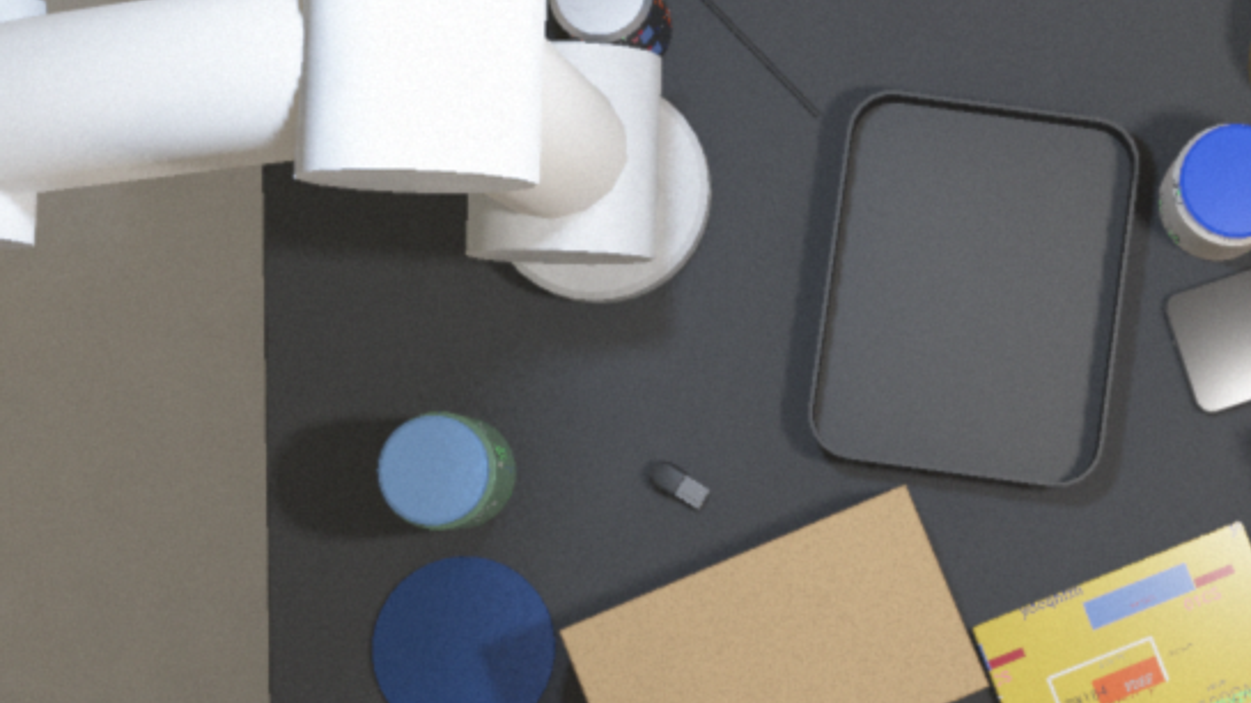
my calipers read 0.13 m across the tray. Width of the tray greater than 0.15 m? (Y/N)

N

